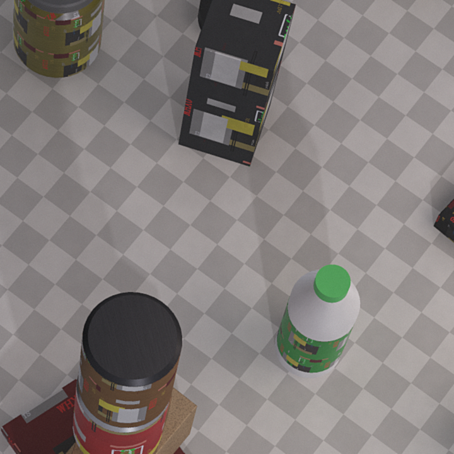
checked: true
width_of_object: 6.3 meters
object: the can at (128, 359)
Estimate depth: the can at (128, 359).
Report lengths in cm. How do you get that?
6.3 meters can't be right, so I'll go by the picture.
Physical size ≈ 7.2 cm
Edge pixels: (81, 350), (176, 369)
Size in pixels = √((176 - 81)² + (369 - 350)²) = 97 px
Focal length ≈ 2240 px
Depth = focal length × physical size / size in pixels = 2240 × 7.2 / 97 = 166.3 cm
